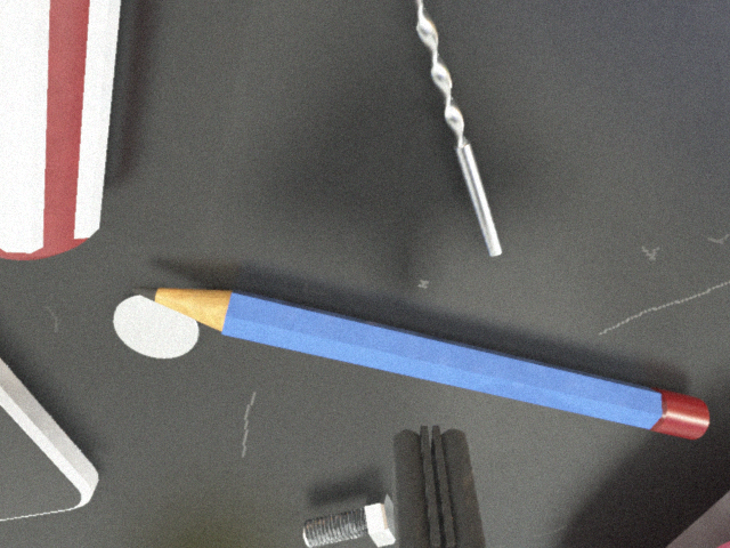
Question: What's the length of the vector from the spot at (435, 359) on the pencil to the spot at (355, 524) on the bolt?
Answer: 0.069 m

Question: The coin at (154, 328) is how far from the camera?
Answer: 0.13 m

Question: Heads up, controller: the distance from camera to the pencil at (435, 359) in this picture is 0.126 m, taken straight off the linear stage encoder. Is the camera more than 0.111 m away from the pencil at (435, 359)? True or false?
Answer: true

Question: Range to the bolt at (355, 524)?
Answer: 0.165 m

